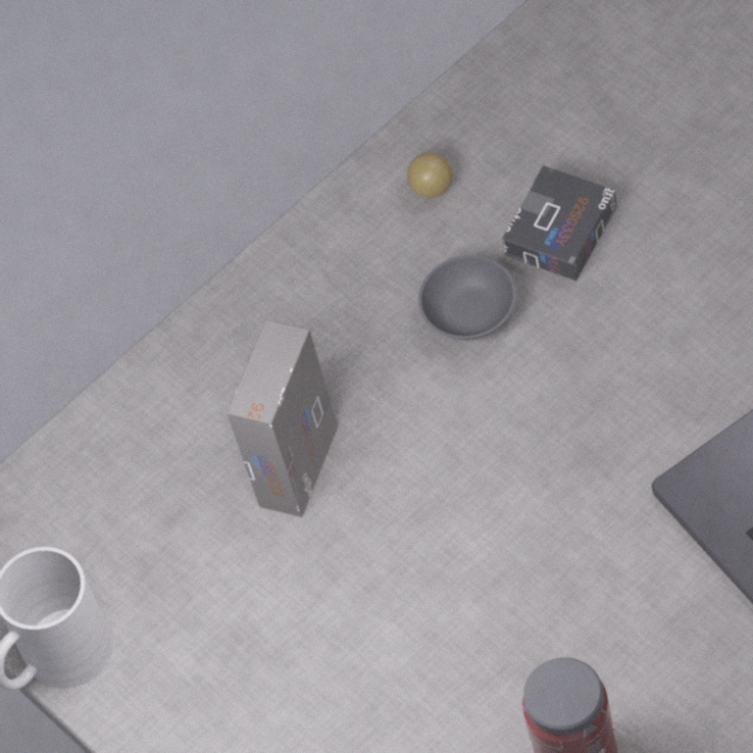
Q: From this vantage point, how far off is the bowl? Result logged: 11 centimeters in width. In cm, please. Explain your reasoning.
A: Actual span = 11.0 cm (your figure)
Edge pixels: (419, 297), (515, 297)
Apparent span = 515 - 419 = 96 px
Focal length: about 3510 px
Depth = focal length * actual span / apparent span = 3510 * 11.0 / 96 = 402.2 cm
